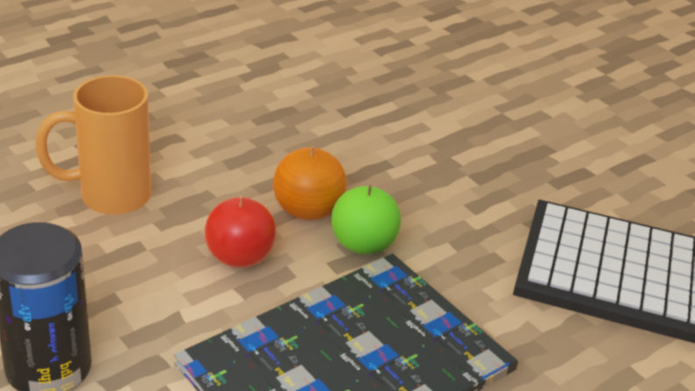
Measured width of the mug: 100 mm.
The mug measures 100 mm across.
